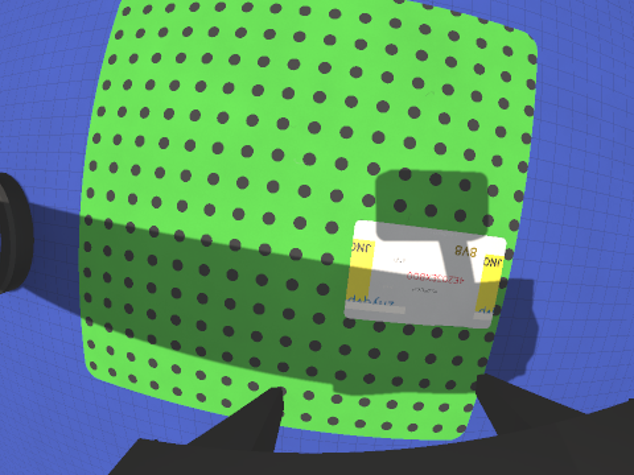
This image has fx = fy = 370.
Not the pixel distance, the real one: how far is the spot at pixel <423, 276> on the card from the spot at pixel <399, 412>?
around 8.8 centimetres
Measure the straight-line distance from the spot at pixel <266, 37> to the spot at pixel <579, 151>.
around 19.5 centimetres
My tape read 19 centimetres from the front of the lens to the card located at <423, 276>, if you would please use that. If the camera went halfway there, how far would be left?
9.5 centimetres
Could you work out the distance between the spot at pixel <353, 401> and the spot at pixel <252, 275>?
around 9.5 centimetres
